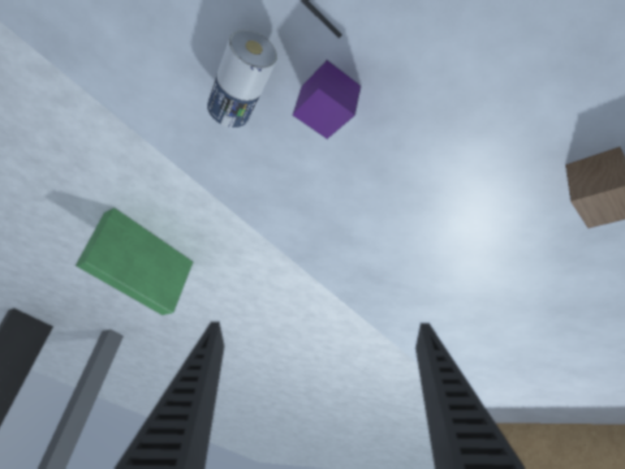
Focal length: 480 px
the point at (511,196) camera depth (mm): 398
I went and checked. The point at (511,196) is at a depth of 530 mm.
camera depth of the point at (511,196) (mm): 530
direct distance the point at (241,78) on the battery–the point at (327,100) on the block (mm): 77
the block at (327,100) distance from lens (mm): 417
